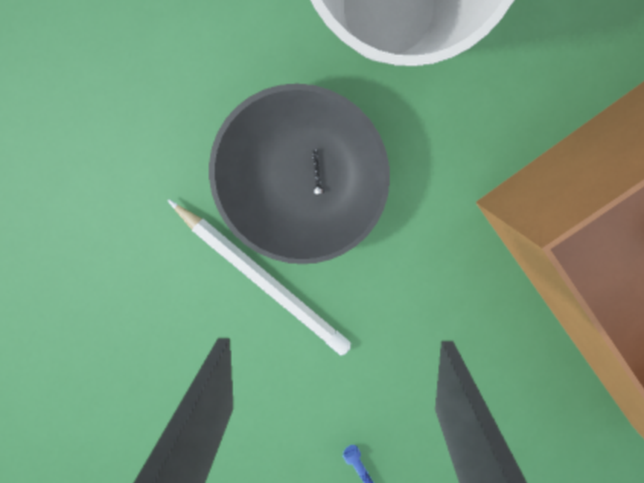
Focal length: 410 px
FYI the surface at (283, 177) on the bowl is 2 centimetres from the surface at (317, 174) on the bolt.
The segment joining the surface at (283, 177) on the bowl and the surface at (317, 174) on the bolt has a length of 2 centimetres.
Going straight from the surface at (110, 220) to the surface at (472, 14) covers 22.3 centimetres.
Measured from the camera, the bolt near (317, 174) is 22.8 centimetres away.
